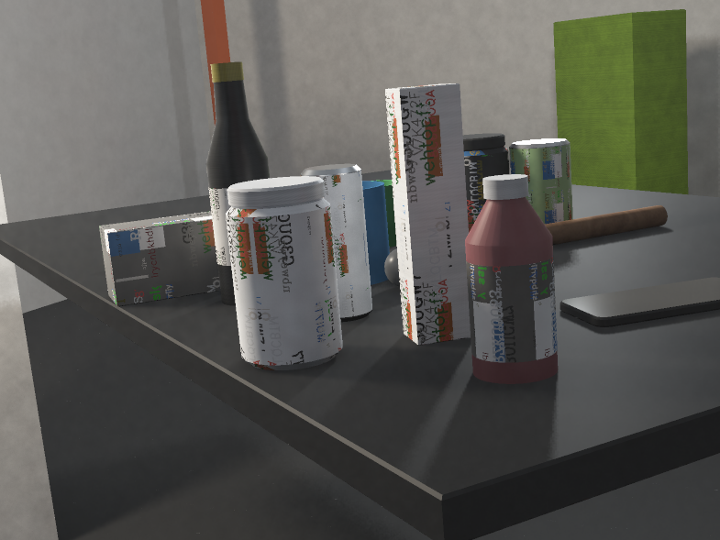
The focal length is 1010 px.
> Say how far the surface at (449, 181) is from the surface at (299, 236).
~128 mm
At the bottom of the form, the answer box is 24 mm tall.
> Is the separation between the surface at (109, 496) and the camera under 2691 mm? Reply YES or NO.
YES
